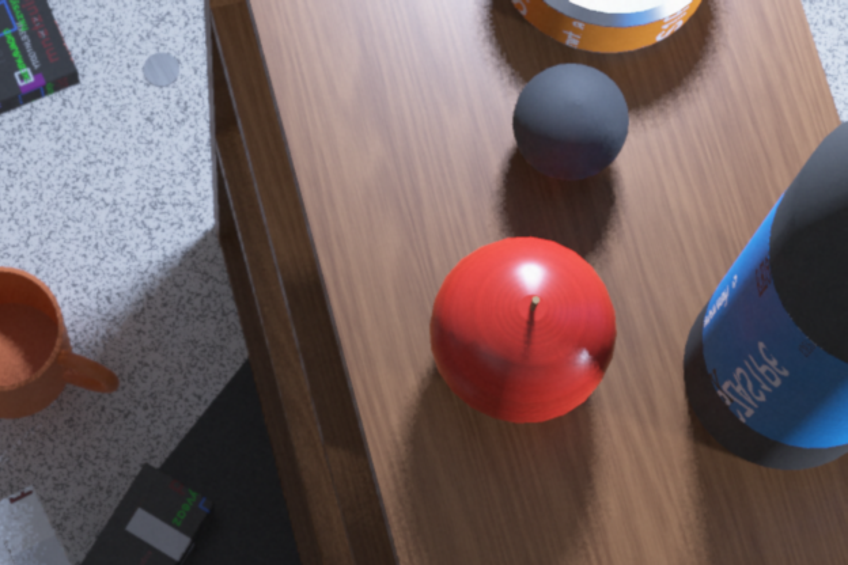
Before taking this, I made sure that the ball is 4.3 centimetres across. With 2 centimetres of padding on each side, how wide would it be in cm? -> It works out to 8.3 centimetres.
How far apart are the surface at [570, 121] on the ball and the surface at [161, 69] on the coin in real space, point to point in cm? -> I get 70.2 centimetres.
